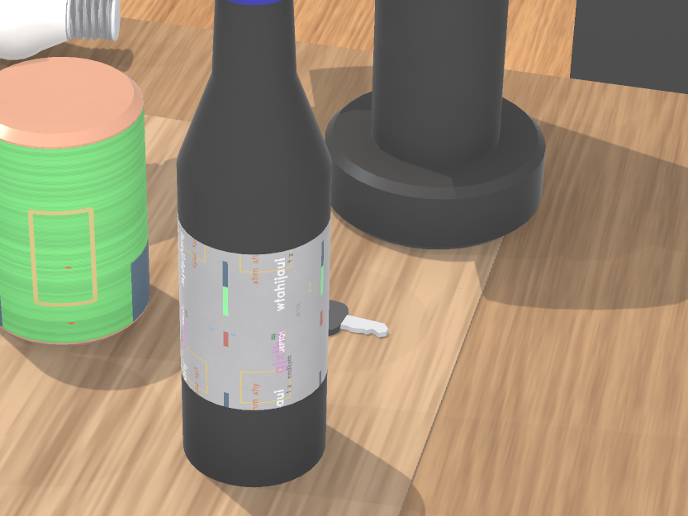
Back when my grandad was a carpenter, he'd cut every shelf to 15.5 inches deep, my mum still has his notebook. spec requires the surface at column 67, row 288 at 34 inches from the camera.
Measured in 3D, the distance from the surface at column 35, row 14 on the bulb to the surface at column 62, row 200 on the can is 10.3 inches.
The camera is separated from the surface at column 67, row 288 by 38.3 inches.
